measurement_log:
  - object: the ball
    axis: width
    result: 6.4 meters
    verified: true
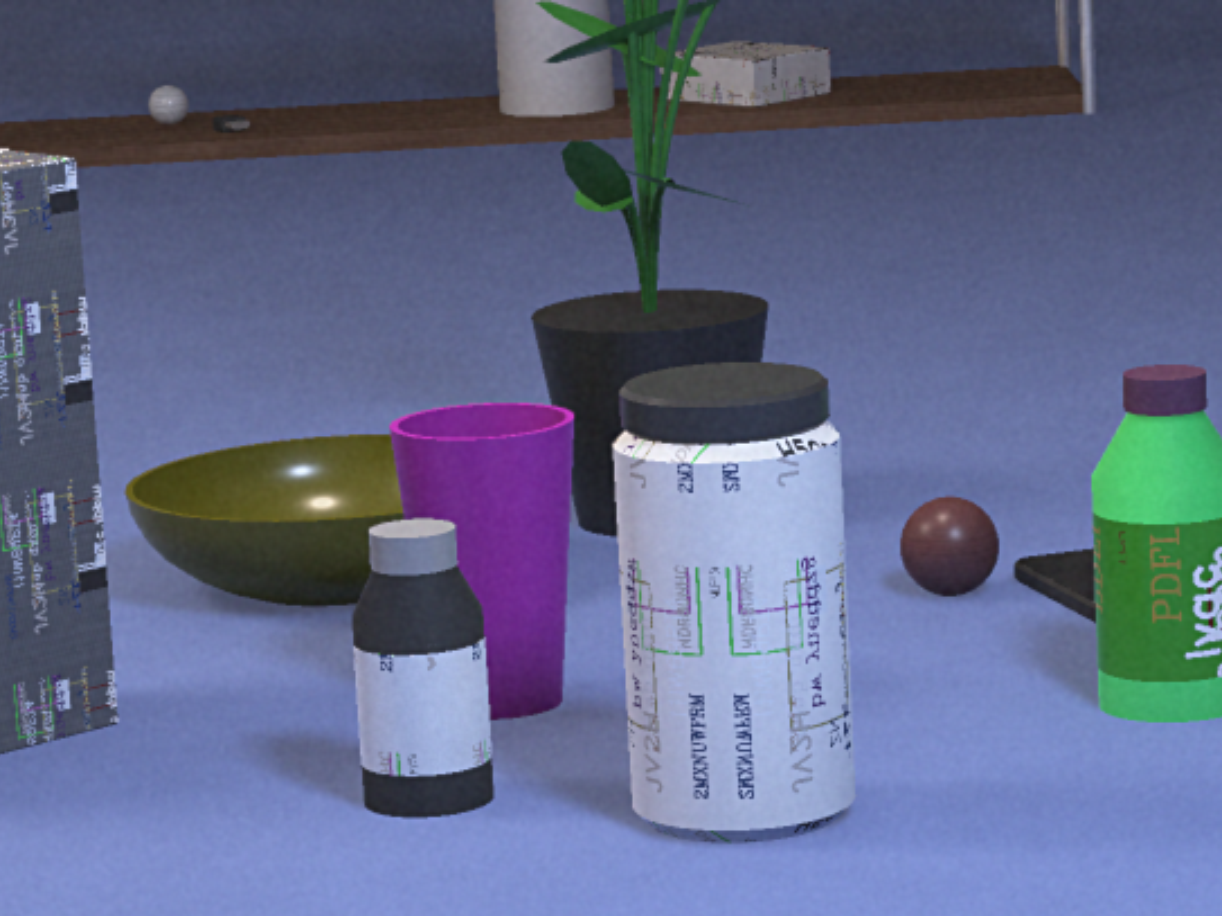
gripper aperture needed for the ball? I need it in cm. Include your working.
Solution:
6.4 meters can't be right, so I'll go by the picture.
Depth ~ 201.1 cm
Edges: (901, 546), (998, 546)
Size in pixels = 998 - 901 = 97 px
Focal length ~ 5050 px
Actual size = depth * size in pixels / focal length = 201.1 * 97 / 5050 = 3.9 cm
